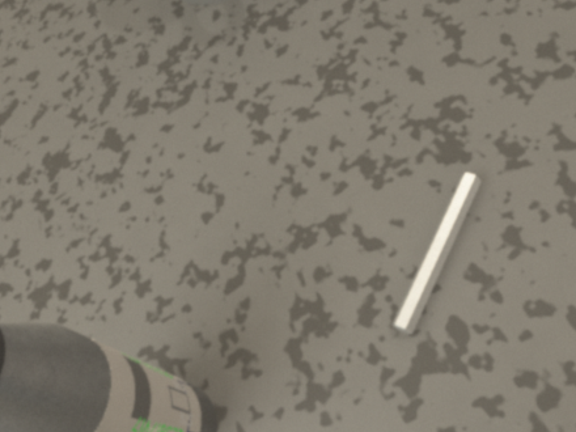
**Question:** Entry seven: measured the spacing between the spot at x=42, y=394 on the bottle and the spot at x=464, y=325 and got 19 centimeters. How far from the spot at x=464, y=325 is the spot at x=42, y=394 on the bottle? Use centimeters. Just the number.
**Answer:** 19

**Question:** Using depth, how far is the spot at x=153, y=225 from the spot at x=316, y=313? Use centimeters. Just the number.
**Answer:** 13.1

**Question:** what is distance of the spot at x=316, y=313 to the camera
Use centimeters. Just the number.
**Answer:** 32.1

